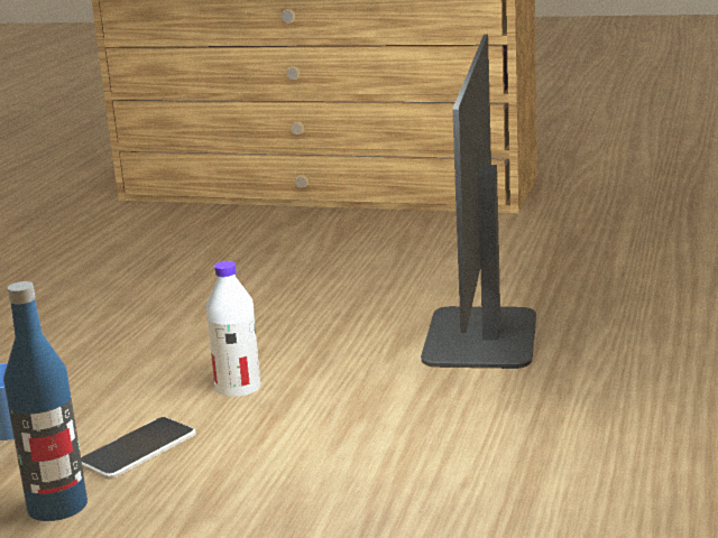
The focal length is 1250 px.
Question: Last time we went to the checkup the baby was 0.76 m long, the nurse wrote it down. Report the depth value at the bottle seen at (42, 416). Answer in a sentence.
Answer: The range from the camera to the bottle seen at (42, 416) is 1.51 m.

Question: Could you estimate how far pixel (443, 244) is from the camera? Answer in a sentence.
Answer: The depth of pixel (443, 244) is 2.41 m.

